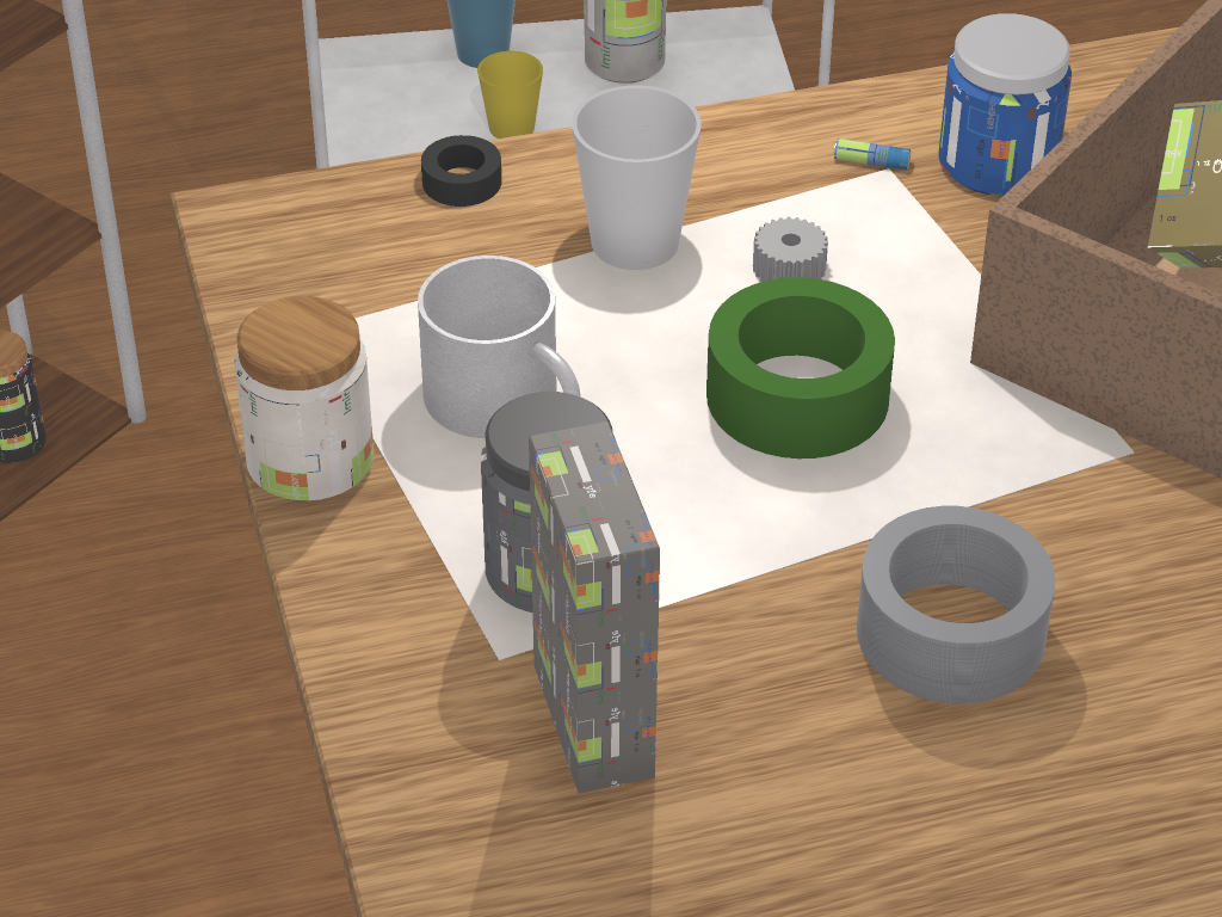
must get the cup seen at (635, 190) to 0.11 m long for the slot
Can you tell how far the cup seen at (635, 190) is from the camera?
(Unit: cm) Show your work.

Real span ≈ 11.5 cm
Edges: (630, 86), (659, 264)
Span in pixels = sqrt((659 - 630)^2 + (264 - 86)^2) = 180 px
Focal length ≈ 2700 px
Depth = focal length * real span / span in pixels = 2700 * 11.5 / 180 = 172.5 cm
